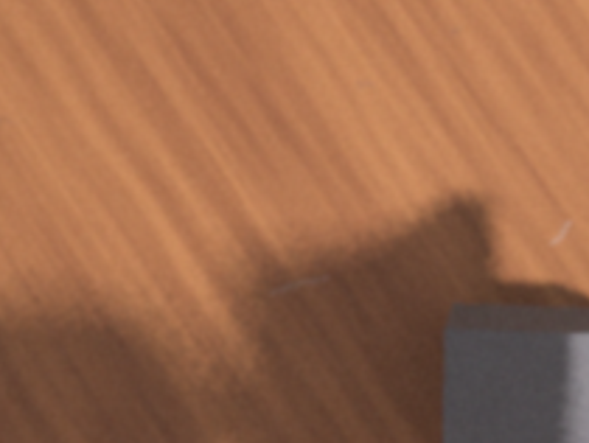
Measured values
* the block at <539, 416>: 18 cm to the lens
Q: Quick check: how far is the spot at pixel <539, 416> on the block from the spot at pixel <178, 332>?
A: Straight line: 7.5 cm.
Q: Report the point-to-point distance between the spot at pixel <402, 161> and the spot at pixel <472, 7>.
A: Straight line: 3.2 cm.
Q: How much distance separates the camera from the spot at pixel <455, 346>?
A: Depth: 18.2 cm.
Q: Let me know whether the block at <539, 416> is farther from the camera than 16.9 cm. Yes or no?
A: yes
